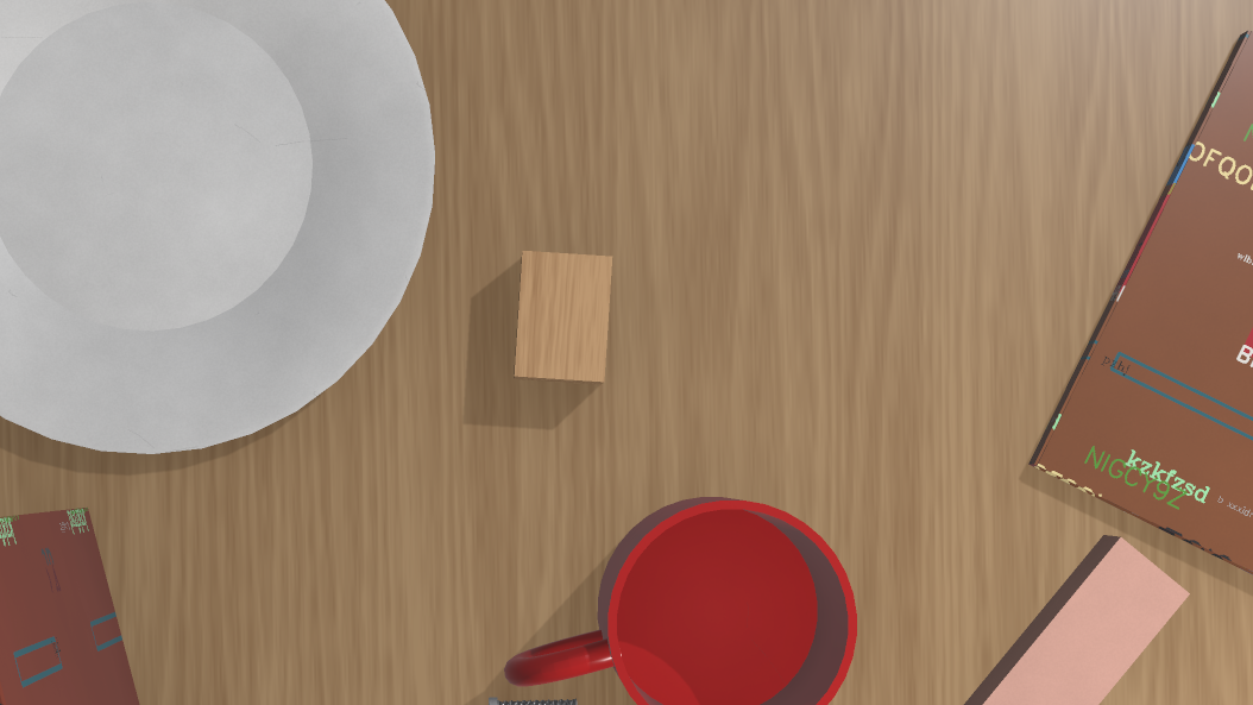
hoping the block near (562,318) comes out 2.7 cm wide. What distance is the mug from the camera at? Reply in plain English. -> 119.3 cm from the camera.
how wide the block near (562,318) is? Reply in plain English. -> Approximately 3.1 cm.
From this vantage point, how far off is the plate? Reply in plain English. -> Its depth is about 119.3 cm.
